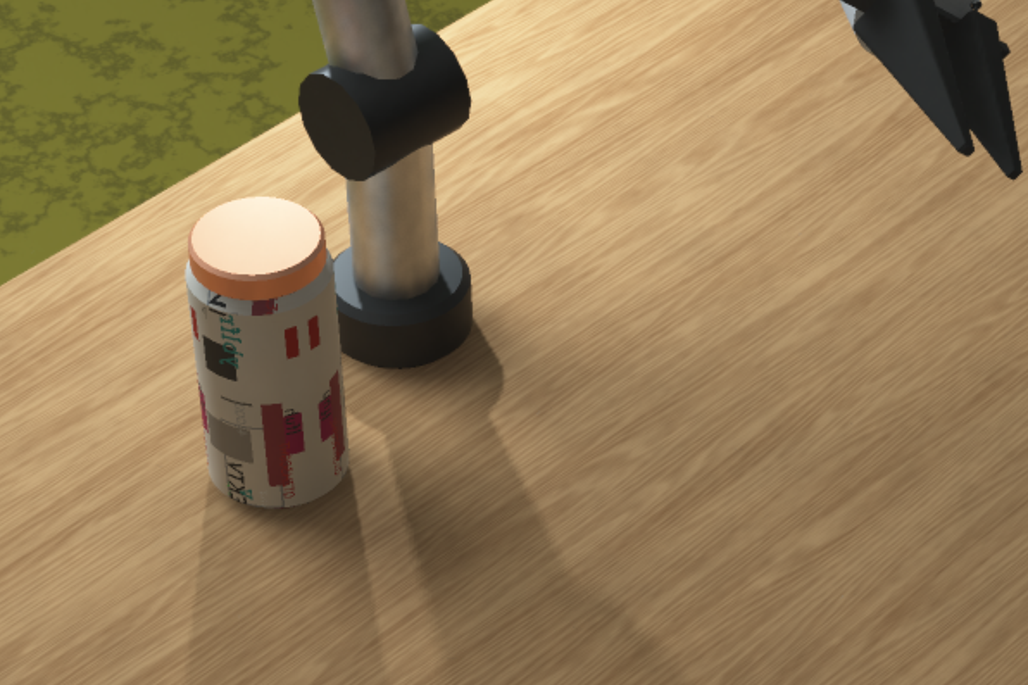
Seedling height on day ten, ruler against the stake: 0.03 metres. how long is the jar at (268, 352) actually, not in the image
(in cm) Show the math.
Distance from the camera ≈ 167.5 cm
Opposite edges: (251, 197), (285, 507)
Size in the image = √((285 - 251)² + (507 - 197)²) = 312 px
Focal length ≈ 3550 px
Physical size = distance from the camera × size in the image / focal length = 167.5 × 312 / 3550 = 14.7 cm
